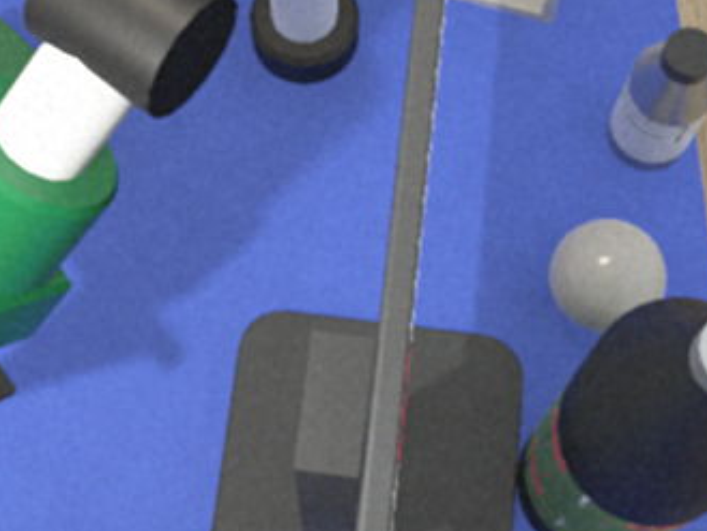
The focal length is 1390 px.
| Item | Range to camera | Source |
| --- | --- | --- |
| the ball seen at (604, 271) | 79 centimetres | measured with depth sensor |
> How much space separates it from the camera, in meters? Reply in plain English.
The distance from the camera to the ball seen at (604, 271) is 0.79 m.
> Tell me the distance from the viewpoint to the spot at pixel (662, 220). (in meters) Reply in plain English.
The camera is separated from the spot at pixel (662, 220) by 0.869 m.
